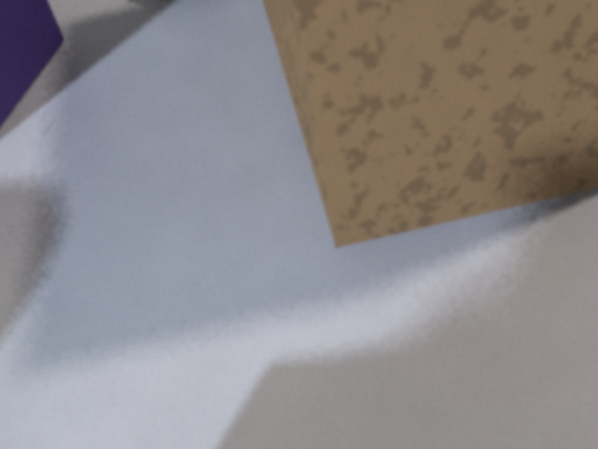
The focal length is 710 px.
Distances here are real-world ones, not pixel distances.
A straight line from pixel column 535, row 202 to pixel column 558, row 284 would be 1.9 centimeters long.
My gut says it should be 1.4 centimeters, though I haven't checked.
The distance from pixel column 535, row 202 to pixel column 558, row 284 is 1.9 centimeters.
